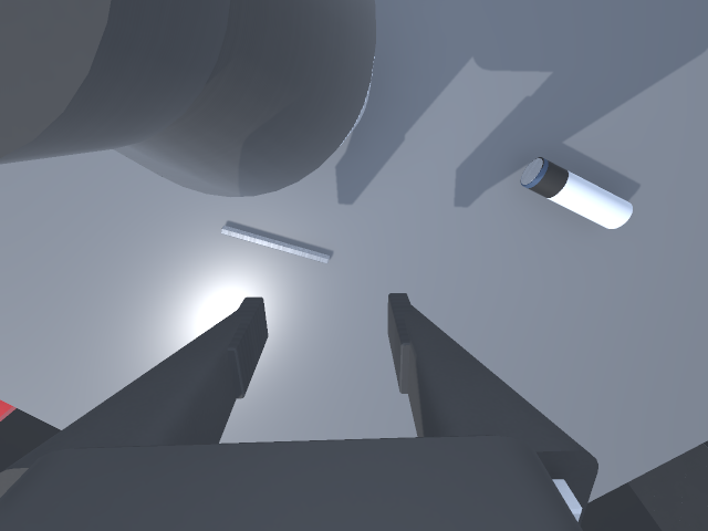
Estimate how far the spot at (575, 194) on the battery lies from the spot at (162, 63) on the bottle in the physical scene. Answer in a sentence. I get 6.8 in.
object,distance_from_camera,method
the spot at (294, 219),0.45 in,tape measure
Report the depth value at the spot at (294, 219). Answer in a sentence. About 6.9 in, going by the photo. Is 0.45 in a typo?
